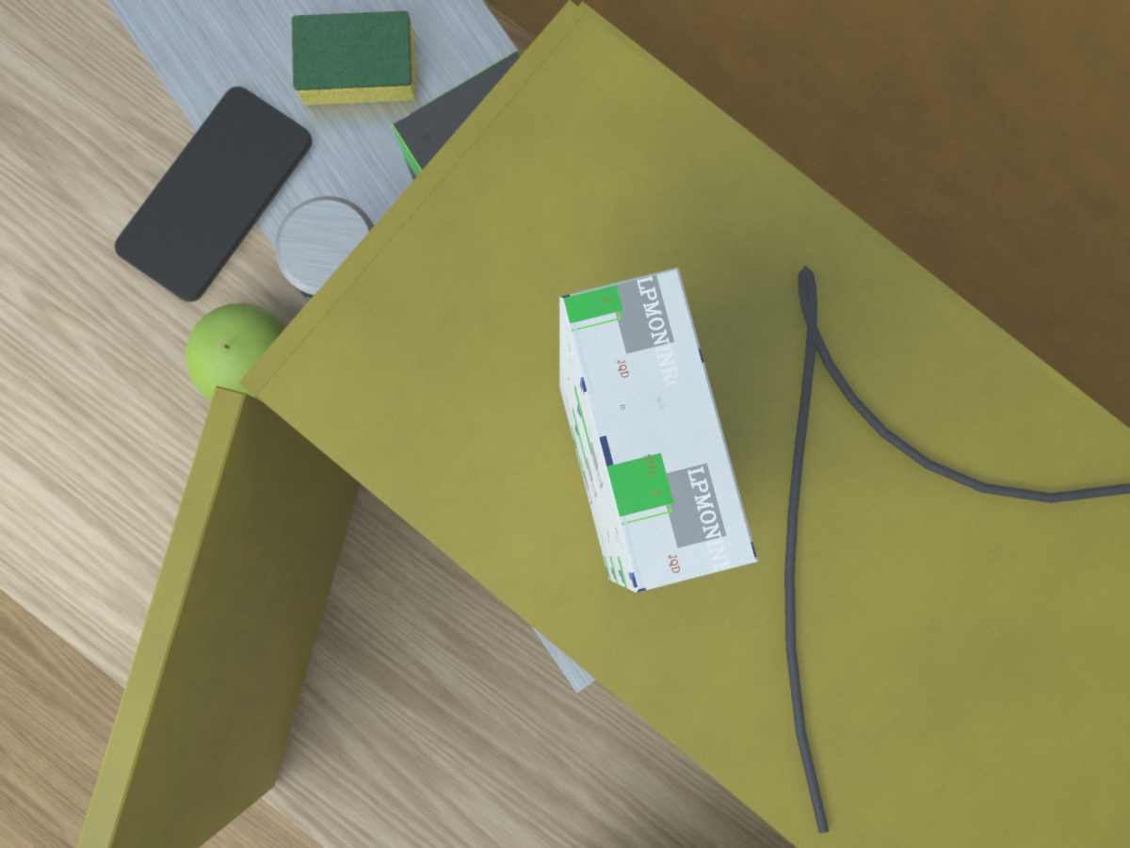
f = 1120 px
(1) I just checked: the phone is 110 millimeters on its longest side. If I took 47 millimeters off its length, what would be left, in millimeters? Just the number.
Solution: 63
